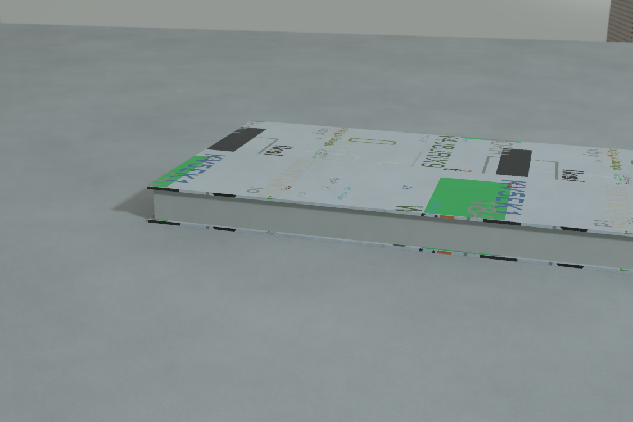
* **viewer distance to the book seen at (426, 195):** 0.322 m.
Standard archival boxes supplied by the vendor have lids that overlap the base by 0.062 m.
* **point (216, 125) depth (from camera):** 0.482 m.
